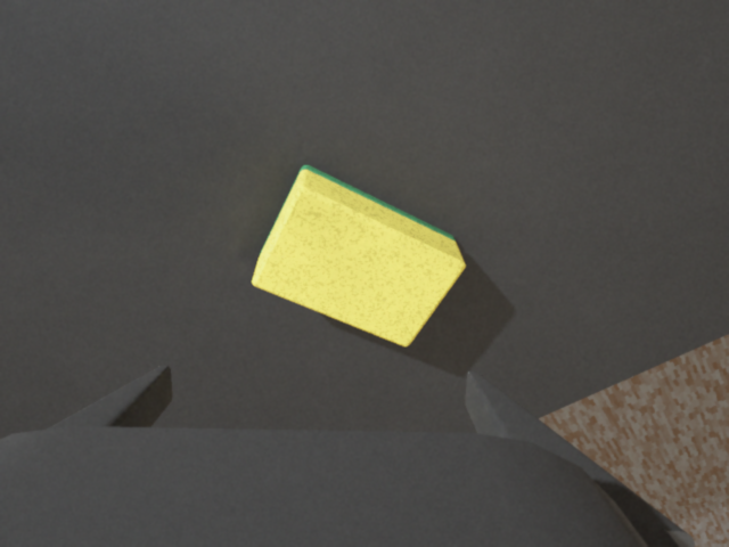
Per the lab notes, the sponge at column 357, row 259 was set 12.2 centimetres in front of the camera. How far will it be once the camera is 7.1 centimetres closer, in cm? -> 5.1 centimetres
